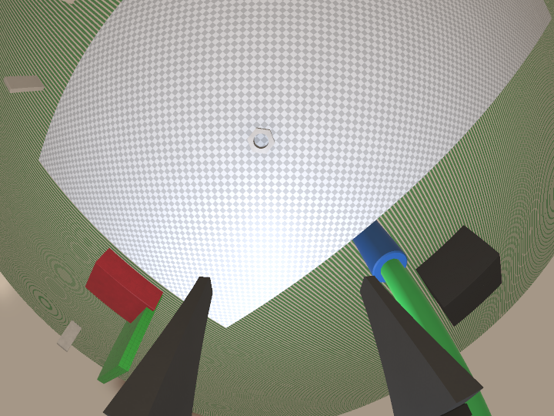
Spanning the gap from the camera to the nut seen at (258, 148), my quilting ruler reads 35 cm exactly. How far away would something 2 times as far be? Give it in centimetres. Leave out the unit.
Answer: 70
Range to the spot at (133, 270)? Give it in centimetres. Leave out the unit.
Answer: 148
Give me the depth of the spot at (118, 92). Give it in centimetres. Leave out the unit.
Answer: 31
